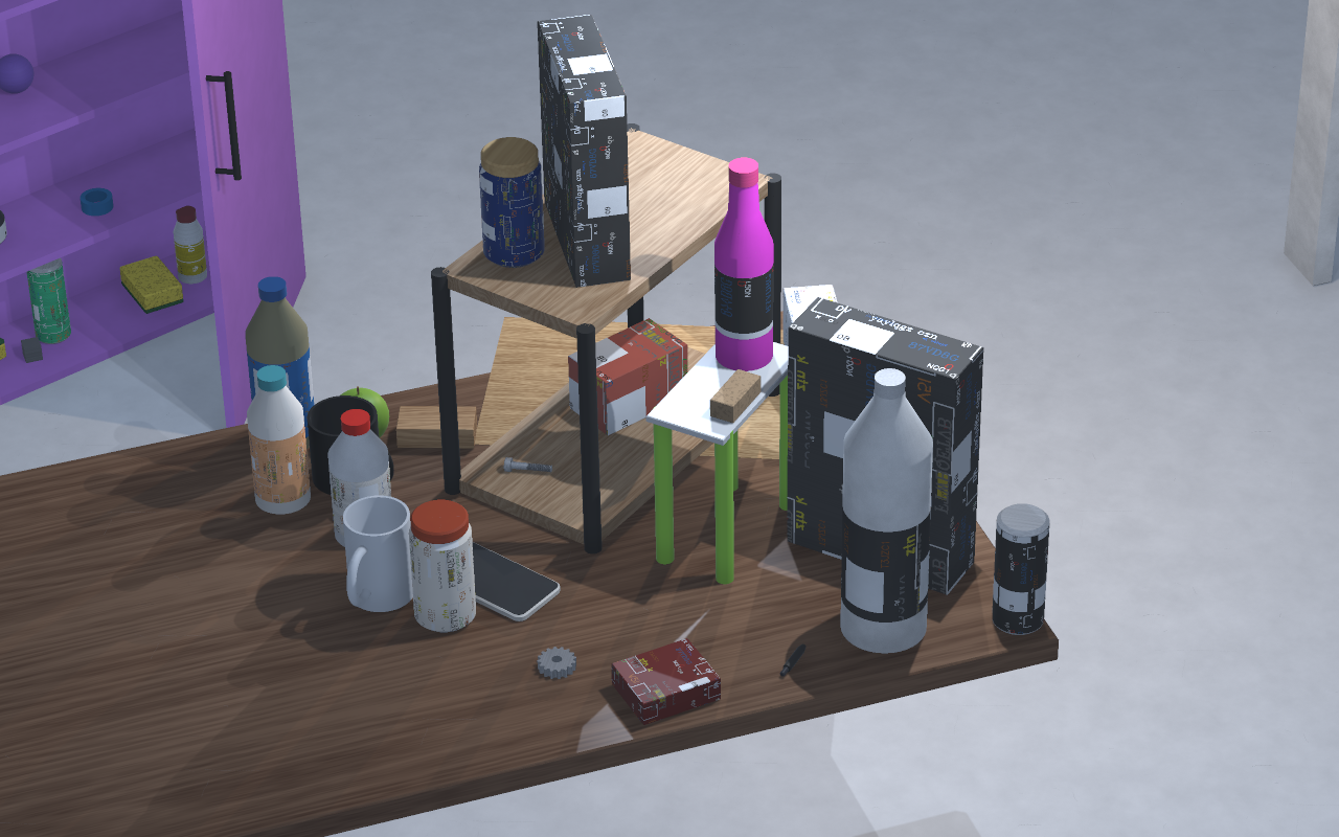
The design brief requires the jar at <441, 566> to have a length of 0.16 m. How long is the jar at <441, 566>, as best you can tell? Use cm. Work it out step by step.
Distance from the camera: about 373.6 cm
Opposite edges: (438, 500), (446, 631)
Span in pixels = sqrt((446 - 438)^2 + (631 - 500)^2) = 131 px
Focal length: about 3680 px
Actual span = distance from the camera * span in pixels / focal length = 373.6 * 131 / 3680 = 13.3 cm
